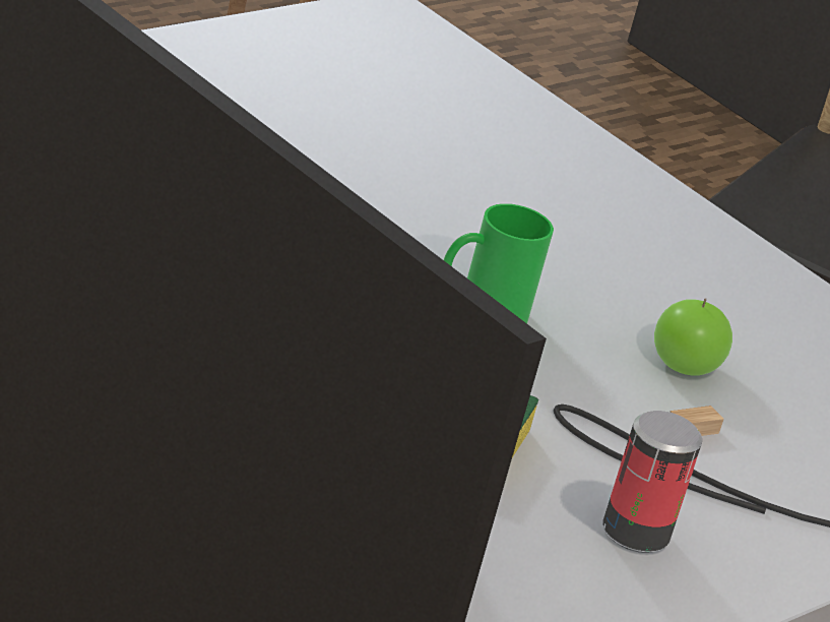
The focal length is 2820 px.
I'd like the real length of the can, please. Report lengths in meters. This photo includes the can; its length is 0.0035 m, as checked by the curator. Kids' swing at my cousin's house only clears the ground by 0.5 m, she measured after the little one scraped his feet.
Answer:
0.0035 m can't be right. It looks like about 0.13 m.
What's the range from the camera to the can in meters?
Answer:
I'd estimate 2.6 m.
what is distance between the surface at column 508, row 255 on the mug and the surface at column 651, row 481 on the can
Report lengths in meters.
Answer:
Close to 0.38 m.
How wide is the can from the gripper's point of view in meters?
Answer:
Looks like 0.06 m.
